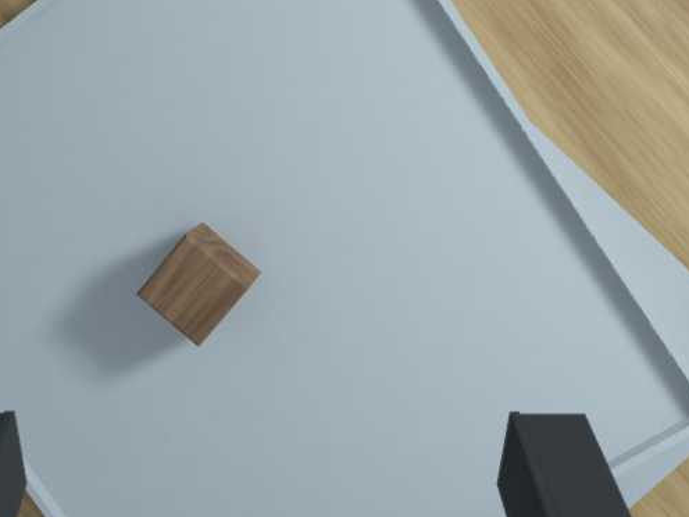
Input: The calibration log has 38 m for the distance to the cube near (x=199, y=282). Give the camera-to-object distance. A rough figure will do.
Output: That 38 m doesn't fit this picture. I'd estimate 38cm.
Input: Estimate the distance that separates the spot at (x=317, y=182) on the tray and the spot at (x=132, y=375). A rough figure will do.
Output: Estimated: 13cm.
